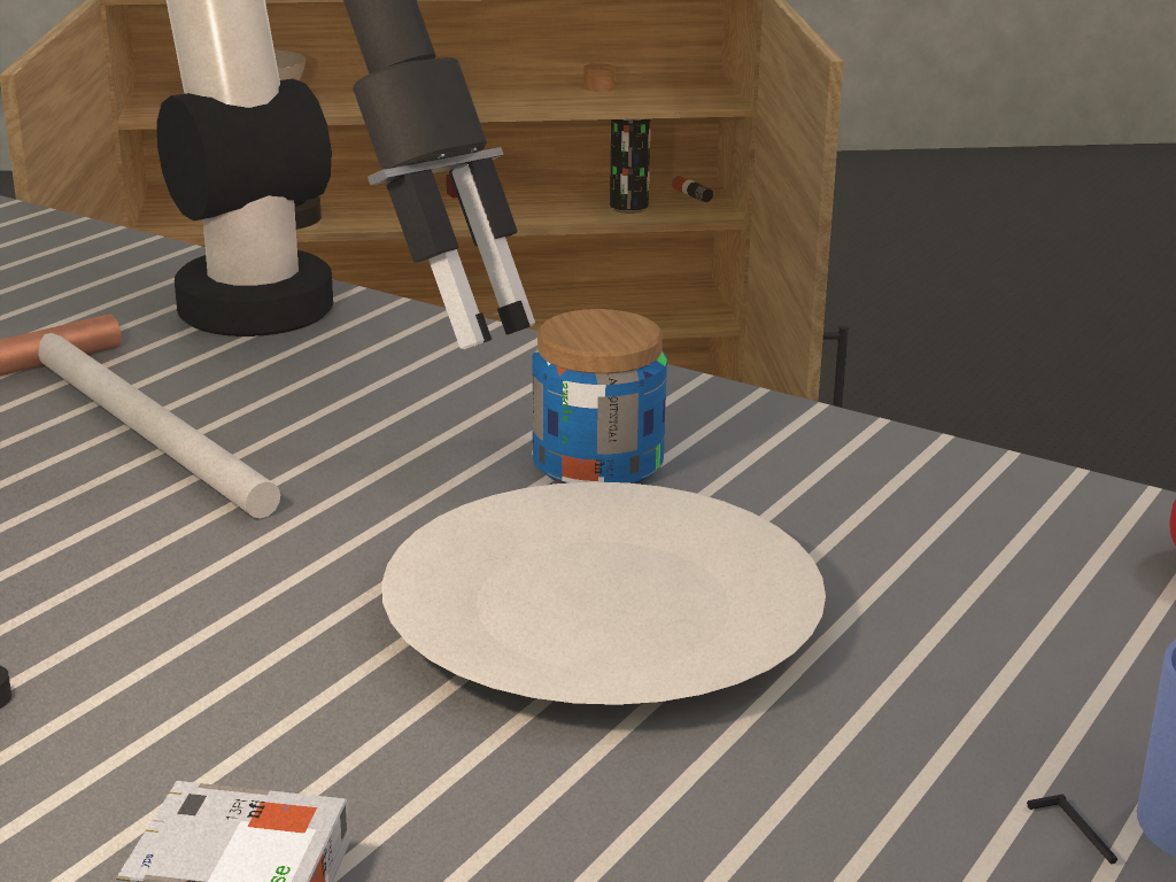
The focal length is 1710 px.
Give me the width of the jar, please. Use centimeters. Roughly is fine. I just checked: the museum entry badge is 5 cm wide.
The physical width of the jar comes out to 9 cm.
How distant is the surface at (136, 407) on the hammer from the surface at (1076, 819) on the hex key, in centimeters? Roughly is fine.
Measured in 3D, the distance from the surface at (1076, 819) on the hex key to the surface at (136, 407) on the hammer is 69 cm.
